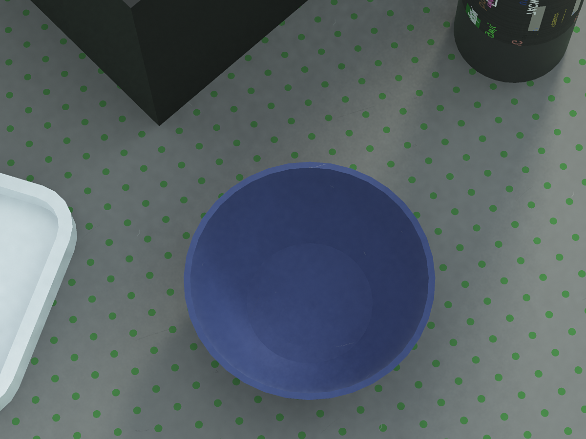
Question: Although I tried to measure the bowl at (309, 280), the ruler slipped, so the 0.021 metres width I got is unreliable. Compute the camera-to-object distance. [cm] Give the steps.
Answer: True size ≈ 11.4 cm
Edge pixels: (188, 311), (430, 250)
Size in the image = √((430 - 188)² + (311 - 250)²) = 250 px
Focal length ≈ 1420 px
Depth = focal length × true size / size in the image = 1420 × 11.4 / 250 = 64.8 cm
